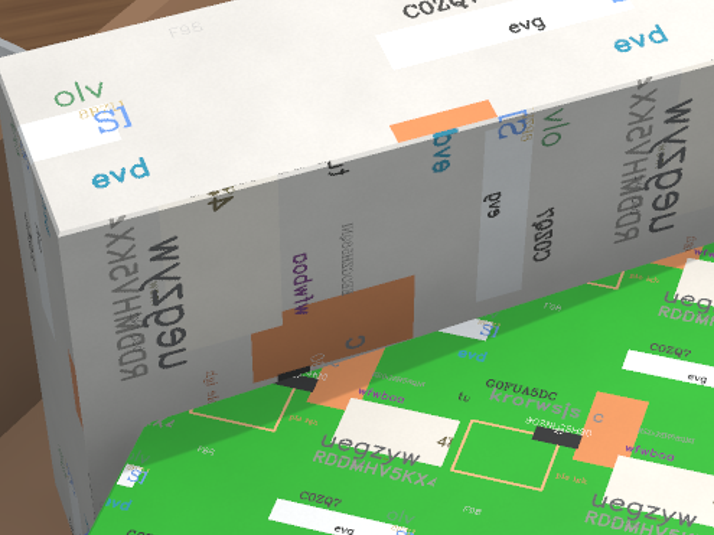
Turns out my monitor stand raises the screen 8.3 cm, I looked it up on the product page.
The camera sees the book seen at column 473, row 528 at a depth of 60.6 cm.
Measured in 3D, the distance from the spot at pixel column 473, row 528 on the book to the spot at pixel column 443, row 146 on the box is 9.3 cm.
